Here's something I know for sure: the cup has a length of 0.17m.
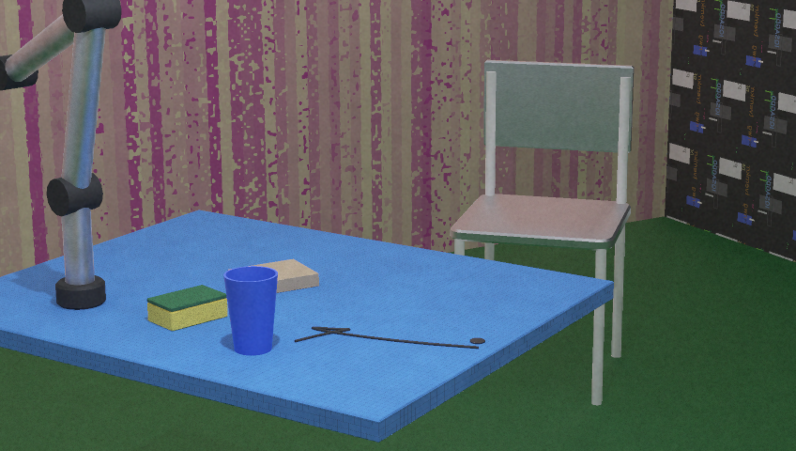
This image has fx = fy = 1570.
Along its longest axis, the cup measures 0.17m.
